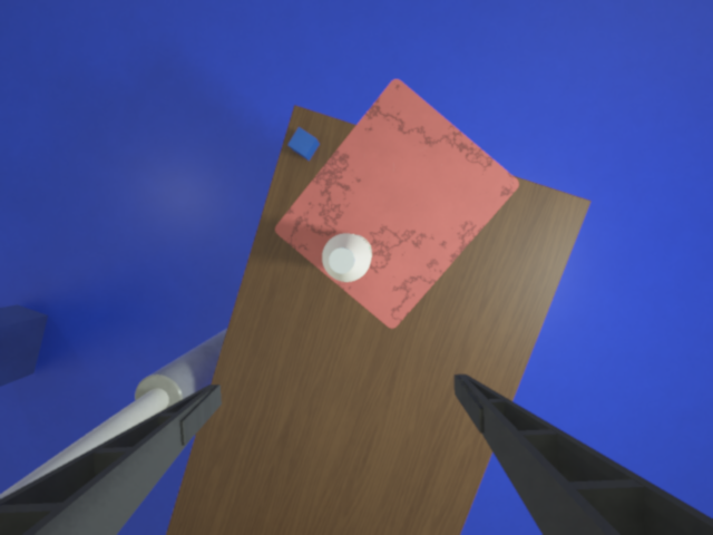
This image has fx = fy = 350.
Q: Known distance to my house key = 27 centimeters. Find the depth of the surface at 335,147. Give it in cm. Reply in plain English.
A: The depth is 60.5 centimeters.
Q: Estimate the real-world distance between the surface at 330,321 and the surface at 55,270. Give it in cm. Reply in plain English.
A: roughly 133.3 centimeters
